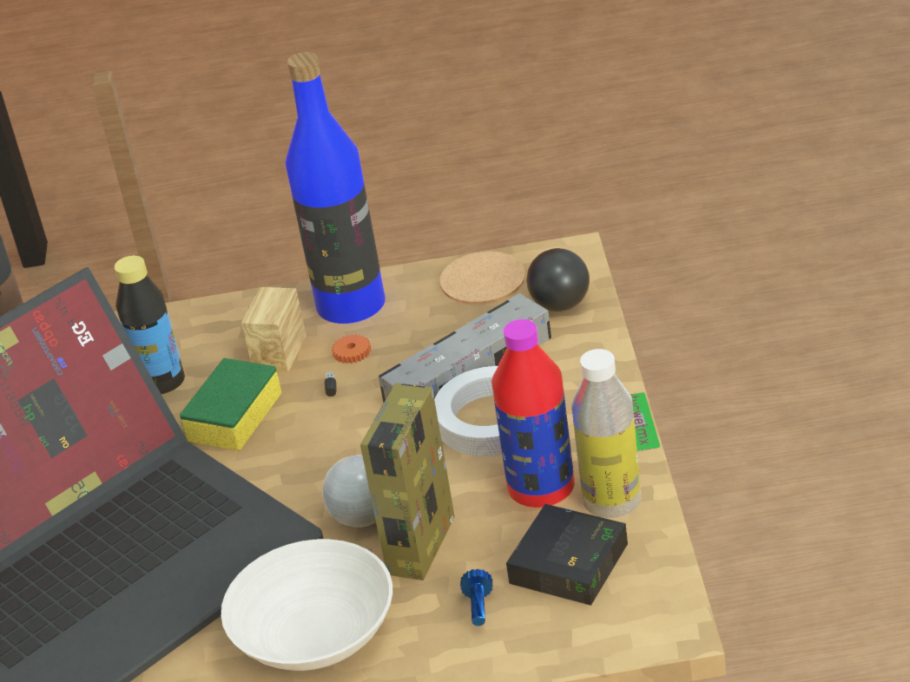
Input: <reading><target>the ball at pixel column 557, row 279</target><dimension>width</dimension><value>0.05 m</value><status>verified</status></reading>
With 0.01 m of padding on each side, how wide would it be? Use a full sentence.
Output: That would be 0.07 m.
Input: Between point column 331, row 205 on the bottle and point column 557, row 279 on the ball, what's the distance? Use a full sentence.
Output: Between point column 331, row 205 on the bottle and point column 557, row 279 on the ball, the distance is 0.19 m.
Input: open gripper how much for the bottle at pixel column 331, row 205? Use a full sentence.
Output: The bottle at pixel column 331, row 205 measures 0.06 m across.
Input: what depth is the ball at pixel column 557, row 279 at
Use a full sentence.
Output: The range from the camera to the ball at pixel column 557, row 279 is 1.53 m.
